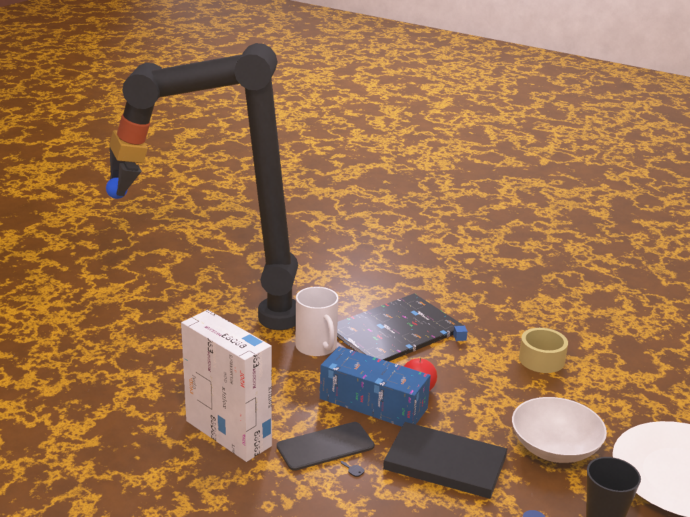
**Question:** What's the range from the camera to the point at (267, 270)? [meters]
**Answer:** 2 m from the camera.

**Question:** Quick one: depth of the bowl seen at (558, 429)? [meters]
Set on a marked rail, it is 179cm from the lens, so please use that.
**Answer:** It's 1.79 m.

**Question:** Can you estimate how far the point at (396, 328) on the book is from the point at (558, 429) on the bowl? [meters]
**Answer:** I get 0.42 m.

